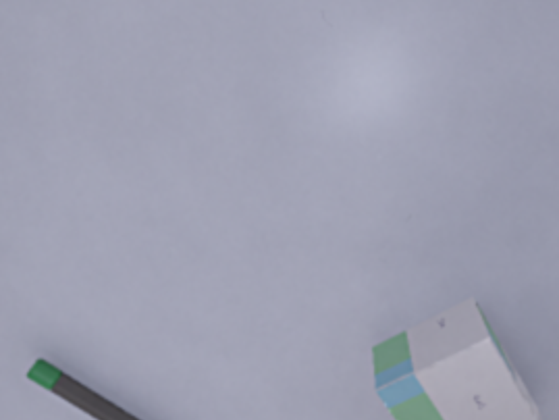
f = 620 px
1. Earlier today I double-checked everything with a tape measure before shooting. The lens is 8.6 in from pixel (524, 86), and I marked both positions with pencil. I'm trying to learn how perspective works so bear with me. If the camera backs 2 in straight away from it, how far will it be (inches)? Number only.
10.6
